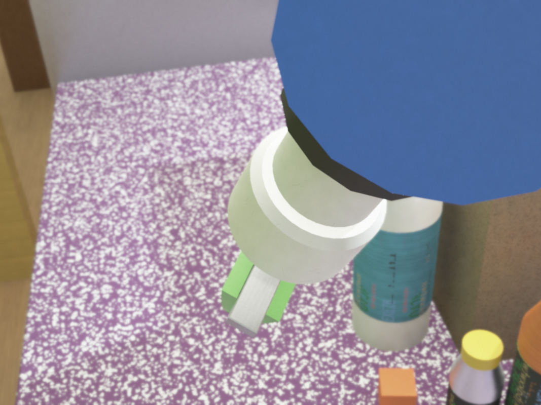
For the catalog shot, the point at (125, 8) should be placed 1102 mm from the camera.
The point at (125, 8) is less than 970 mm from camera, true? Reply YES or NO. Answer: NO
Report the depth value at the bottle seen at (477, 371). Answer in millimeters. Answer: around 596 mm
